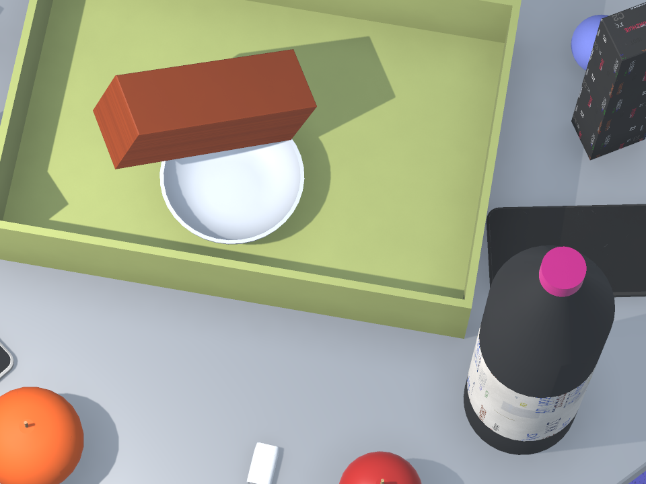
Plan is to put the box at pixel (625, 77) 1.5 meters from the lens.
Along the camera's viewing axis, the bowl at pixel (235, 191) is 2.08 meters out.
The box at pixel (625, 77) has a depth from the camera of 1.95 meters.
